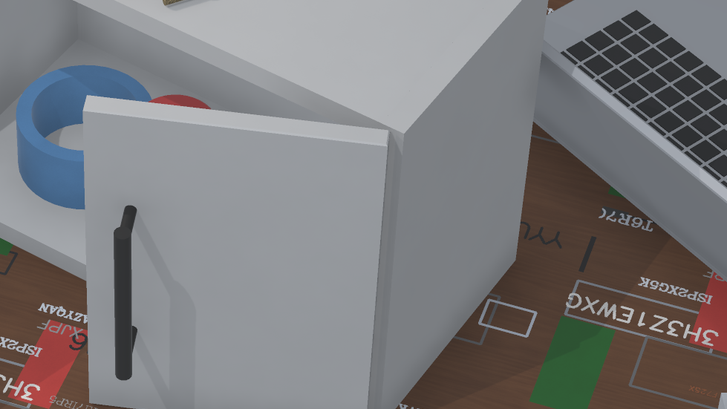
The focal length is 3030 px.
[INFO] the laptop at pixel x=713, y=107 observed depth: 2.24 m.
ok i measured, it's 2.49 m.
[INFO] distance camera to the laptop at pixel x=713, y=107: 2.49 m.
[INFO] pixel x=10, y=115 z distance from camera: 2.44 m.
